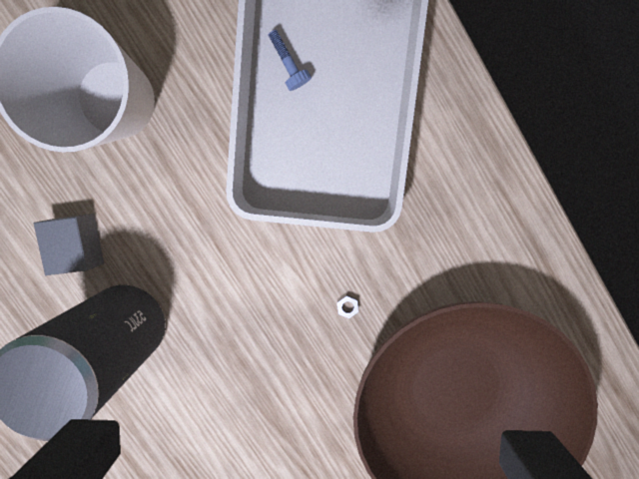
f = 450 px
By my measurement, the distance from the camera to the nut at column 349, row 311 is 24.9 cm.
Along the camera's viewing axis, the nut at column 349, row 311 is 24.9 cm out.
